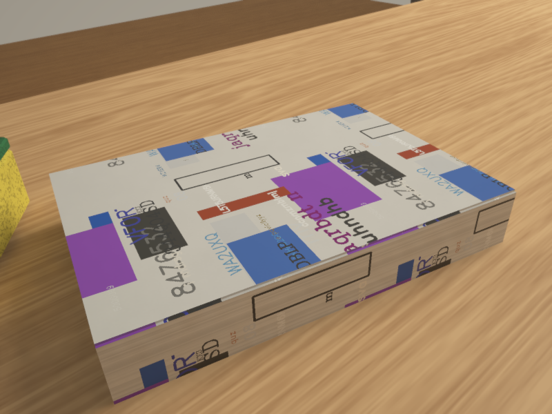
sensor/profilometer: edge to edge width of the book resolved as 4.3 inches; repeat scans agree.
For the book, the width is 4.3 inches.
